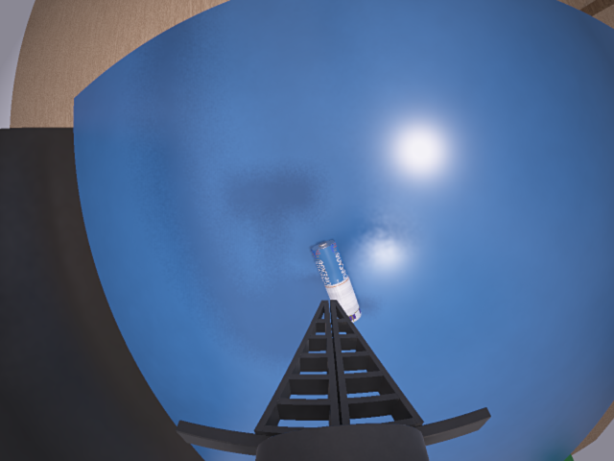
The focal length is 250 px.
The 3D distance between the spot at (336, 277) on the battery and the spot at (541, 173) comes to 214 mm.
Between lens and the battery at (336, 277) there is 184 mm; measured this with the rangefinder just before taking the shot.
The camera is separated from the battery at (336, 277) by 184 mm.
